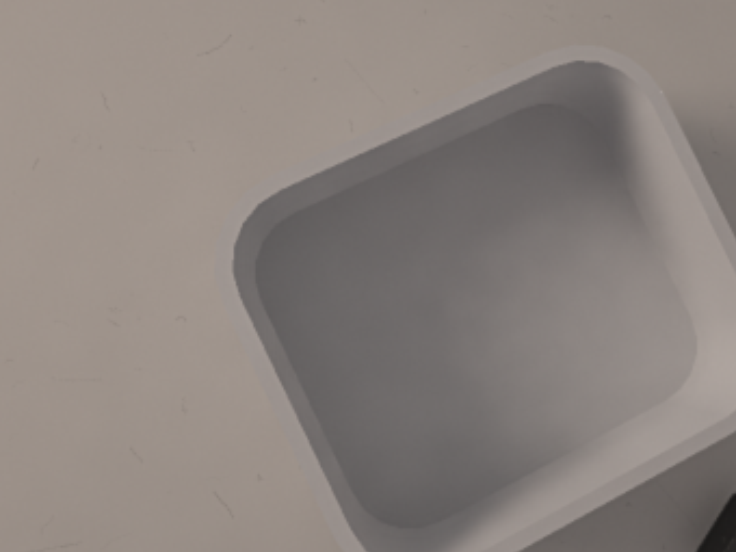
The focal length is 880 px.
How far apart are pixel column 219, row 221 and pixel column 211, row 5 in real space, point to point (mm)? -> 103
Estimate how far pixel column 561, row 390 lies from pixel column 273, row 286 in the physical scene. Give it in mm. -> 144
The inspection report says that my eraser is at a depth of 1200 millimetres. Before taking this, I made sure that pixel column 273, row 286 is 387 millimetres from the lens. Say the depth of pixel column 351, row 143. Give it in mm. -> 322
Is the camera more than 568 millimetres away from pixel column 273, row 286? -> no
